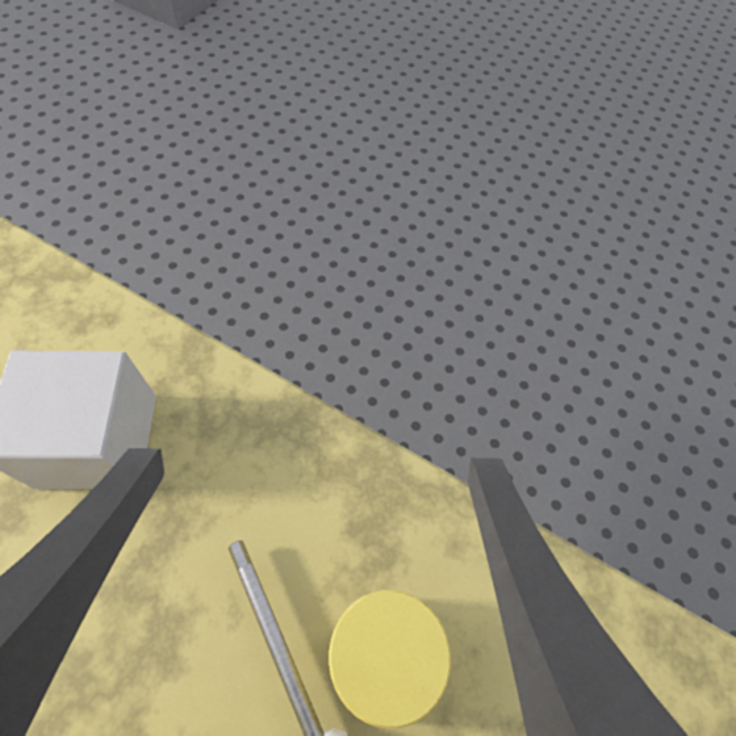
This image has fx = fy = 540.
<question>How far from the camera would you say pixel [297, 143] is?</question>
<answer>about 125.8 centimetres</answer>
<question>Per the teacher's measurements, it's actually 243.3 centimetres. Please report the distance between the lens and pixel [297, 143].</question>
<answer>243.3 centimetres</answer>
